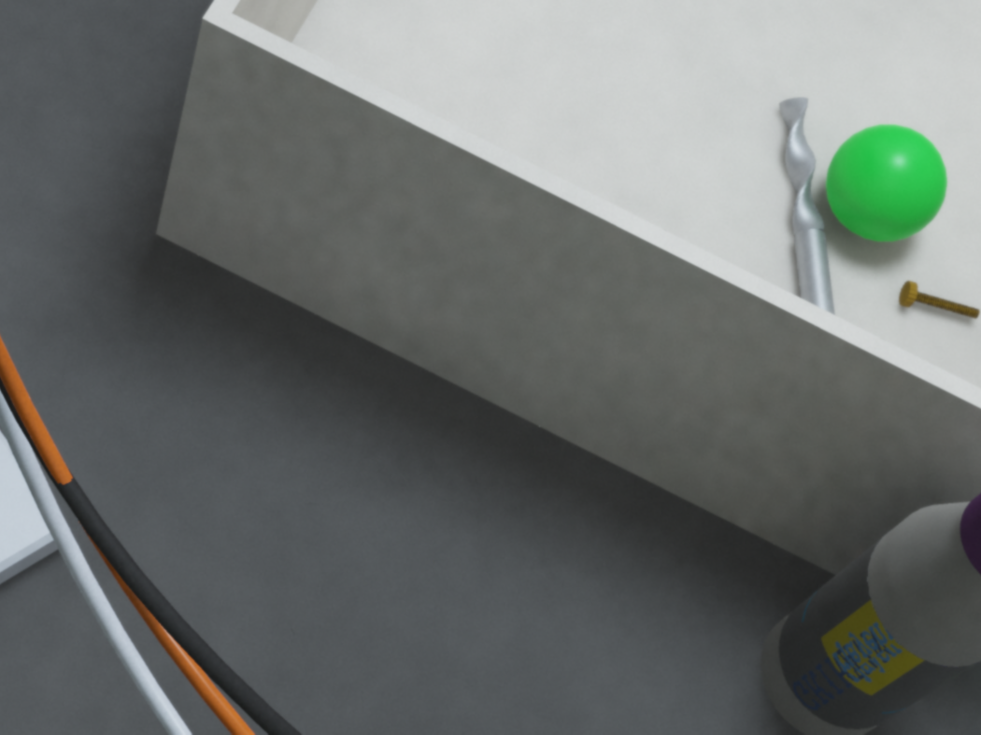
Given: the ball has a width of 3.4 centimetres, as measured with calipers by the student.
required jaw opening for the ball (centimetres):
3.4
